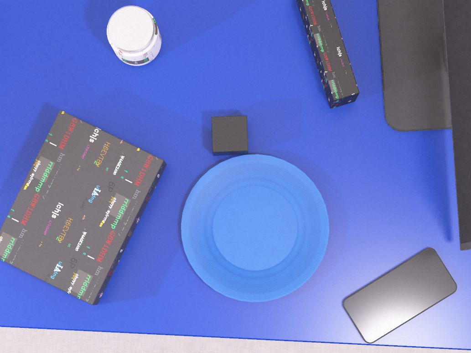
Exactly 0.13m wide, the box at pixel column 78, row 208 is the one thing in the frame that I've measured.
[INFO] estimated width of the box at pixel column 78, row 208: 0.13m
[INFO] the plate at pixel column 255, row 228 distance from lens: 1.51m
